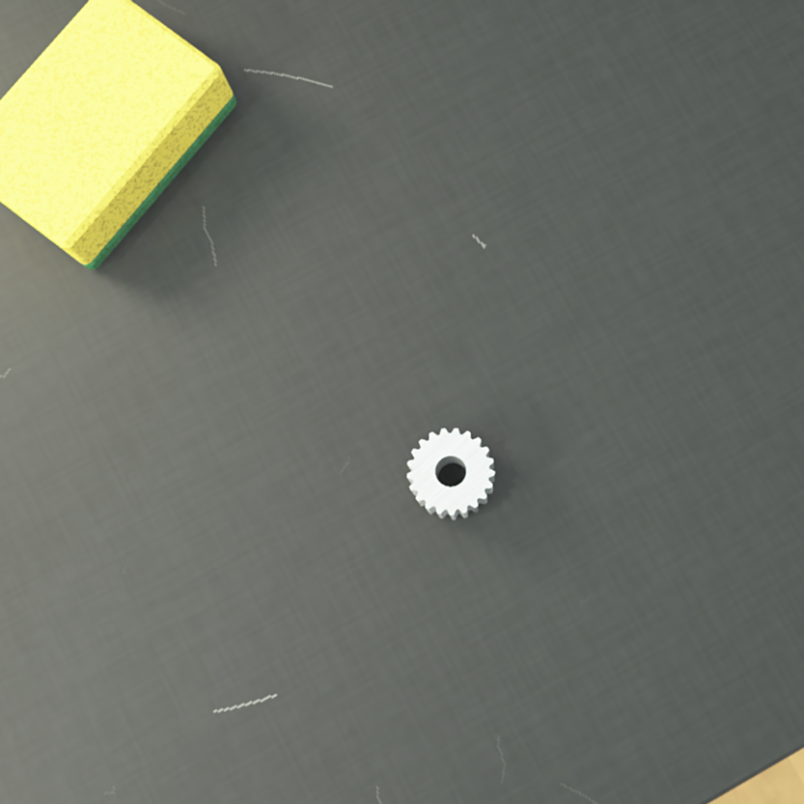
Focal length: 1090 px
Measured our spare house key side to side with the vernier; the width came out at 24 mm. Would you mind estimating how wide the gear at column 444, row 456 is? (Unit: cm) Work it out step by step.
Distance ≈ 38.7 cm
Edge pixels: (408, 473), (493, 473)
Span in pixels = 493 - 408 = 85 px
Real span = distance · span in pixels / focal length = 38.7 · 85 / 1090 = 3.0 cm
